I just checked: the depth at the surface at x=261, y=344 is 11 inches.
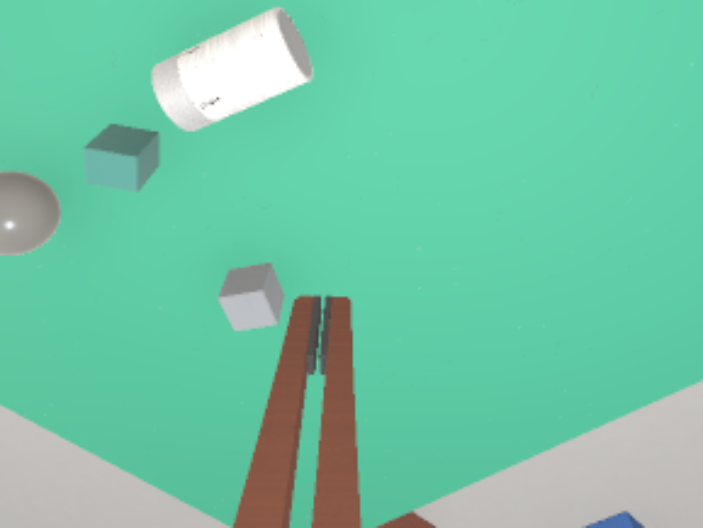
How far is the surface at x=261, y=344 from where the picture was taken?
11 inches
